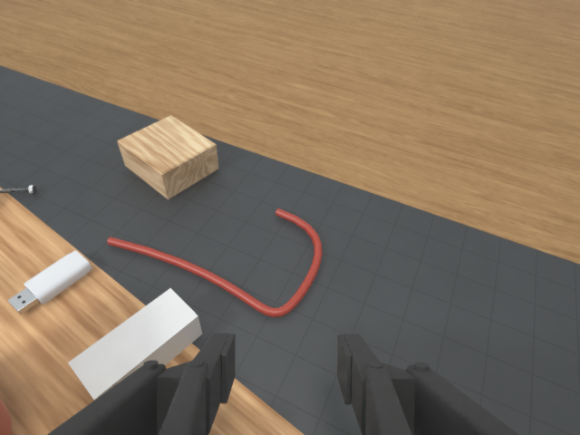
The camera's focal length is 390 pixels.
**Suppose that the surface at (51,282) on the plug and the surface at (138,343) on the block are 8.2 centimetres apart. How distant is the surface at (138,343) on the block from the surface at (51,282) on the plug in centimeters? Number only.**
8.2

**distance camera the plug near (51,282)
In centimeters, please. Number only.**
24.4

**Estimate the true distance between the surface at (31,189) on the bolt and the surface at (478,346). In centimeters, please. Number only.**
33.9

